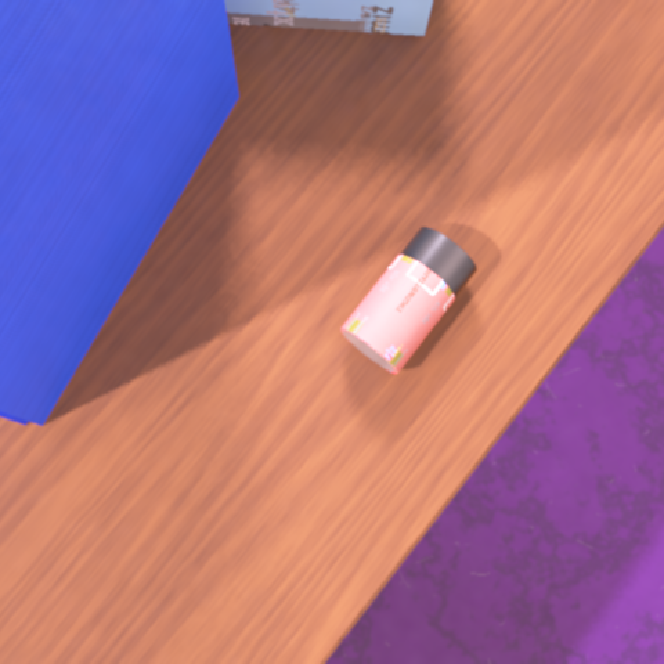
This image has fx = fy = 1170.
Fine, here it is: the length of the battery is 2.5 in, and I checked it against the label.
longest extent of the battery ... 2.5 in
